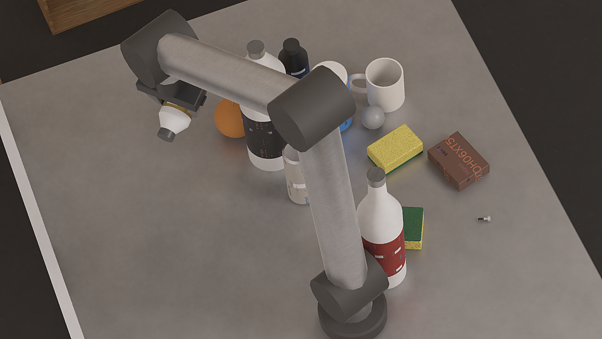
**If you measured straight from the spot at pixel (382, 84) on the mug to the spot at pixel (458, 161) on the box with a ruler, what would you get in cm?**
Approximately 23 cm

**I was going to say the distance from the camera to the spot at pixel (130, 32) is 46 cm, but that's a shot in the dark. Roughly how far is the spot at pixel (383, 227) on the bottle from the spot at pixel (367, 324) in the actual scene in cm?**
Approximately 19 cm

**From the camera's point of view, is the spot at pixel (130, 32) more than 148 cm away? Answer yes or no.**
Yes

